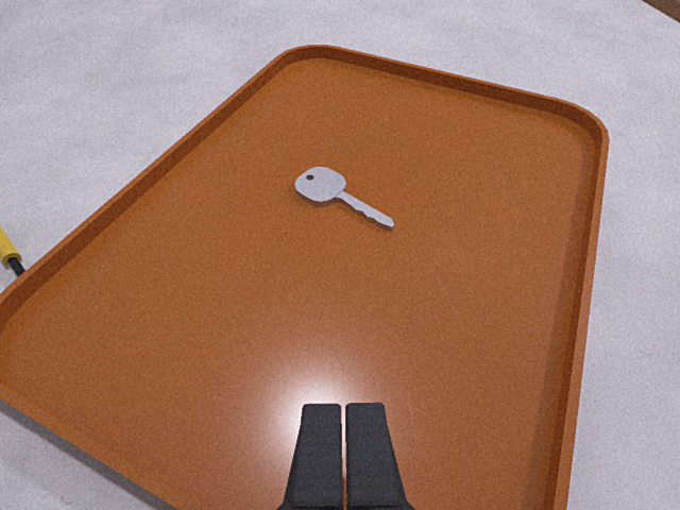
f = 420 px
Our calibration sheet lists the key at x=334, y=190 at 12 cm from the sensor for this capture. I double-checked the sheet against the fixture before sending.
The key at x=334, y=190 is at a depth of 12 cm.
